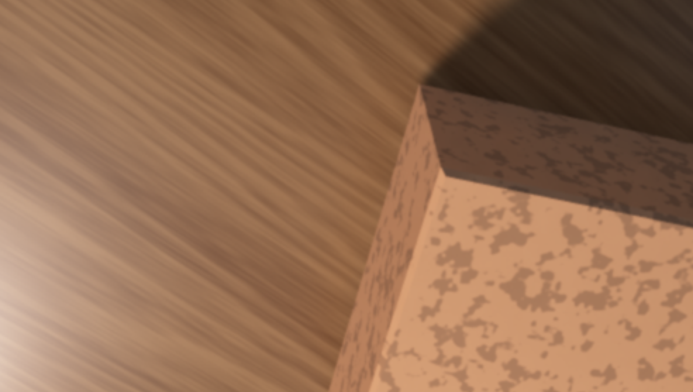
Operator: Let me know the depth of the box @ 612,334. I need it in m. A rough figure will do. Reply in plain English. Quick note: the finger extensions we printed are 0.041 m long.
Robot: The depth of the box @ 612,334 is 0.14 m.
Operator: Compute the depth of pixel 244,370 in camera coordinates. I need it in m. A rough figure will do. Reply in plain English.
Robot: The range from the camera to pixel 244,370 is 0.18 m.
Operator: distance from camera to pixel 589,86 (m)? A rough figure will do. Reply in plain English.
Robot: Pixel 589,86 is at a depth of 0.15 m.
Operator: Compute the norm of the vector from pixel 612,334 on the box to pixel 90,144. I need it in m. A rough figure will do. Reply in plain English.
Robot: The Euclidean distance from pixel 612,334 on the box to pixel 90,144 measures 0.08 m.
